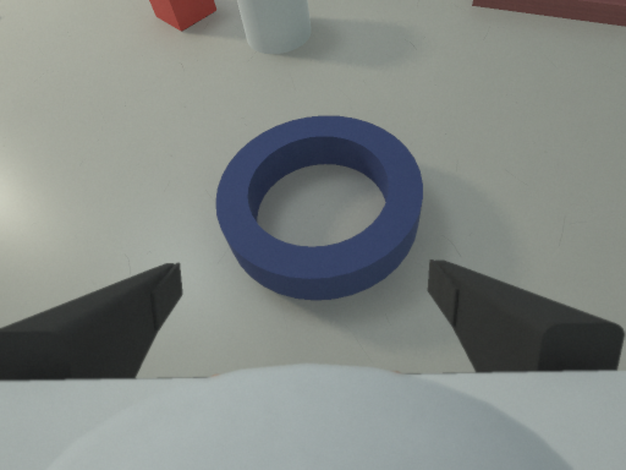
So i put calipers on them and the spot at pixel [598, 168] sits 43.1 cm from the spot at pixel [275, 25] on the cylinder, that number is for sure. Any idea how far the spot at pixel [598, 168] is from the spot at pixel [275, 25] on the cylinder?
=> 43.1 cm
